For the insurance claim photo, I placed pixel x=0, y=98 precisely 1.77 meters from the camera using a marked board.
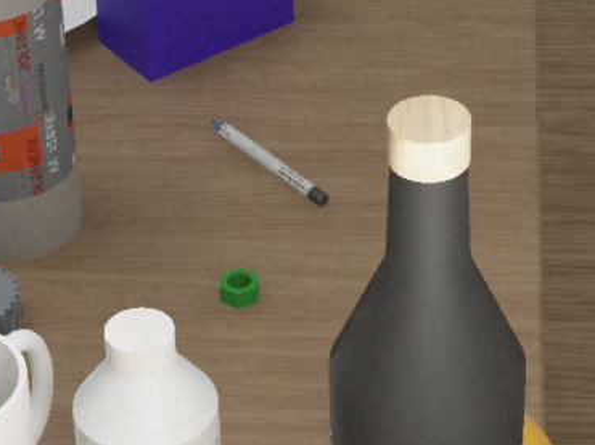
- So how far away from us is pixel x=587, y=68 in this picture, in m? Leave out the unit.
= 3.61
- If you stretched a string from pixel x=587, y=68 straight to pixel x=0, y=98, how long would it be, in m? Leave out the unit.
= 1.94
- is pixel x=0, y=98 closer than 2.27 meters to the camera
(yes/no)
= Yes.
